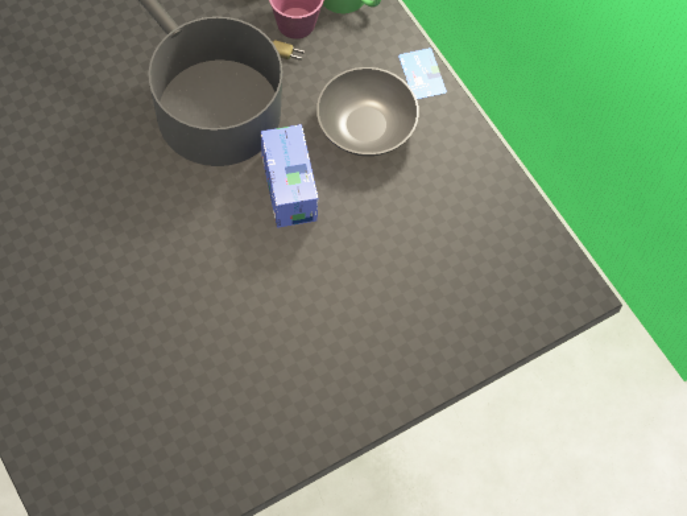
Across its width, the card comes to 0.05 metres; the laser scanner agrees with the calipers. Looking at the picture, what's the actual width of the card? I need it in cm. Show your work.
Physical size = 5.0 cm (your figure)
So the width is 5.0 cm.
